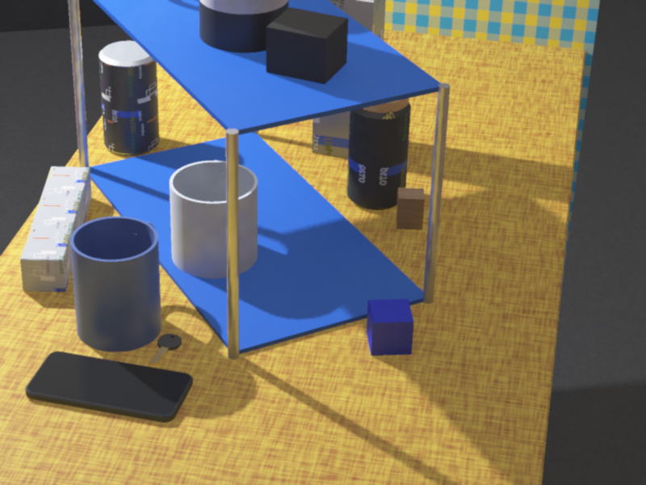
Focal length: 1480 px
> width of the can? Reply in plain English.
I'd estimate 0.06 meters.
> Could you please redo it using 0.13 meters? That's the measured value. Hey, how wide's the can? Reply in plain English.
0.13 meters wide.
